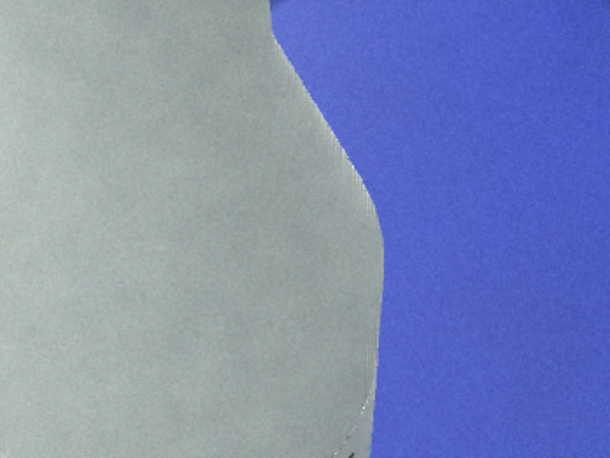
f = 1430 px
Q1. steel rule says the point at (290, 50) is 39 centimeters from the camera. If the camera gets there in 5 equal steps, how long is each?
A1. 7.8 centimeters

